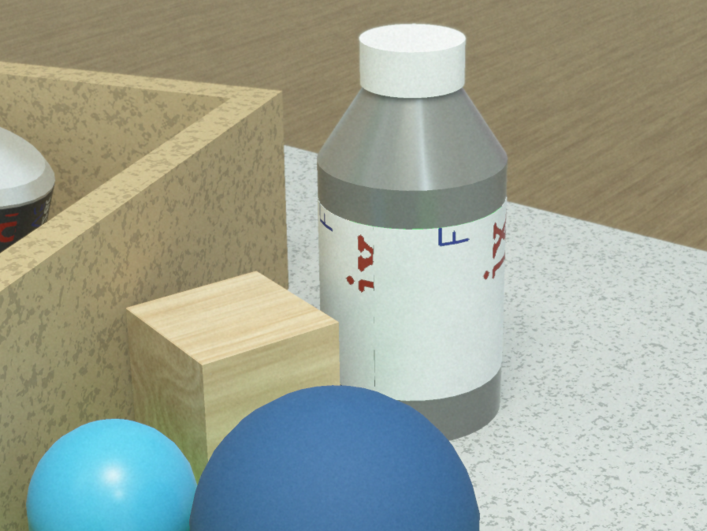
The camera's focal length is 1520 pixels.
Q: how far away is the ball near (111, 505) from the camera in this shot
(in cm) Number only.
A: 36.3
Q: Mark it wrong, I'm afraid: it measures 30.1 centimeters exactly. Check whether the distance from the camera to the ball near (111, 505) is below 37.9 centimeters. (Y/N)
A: Y
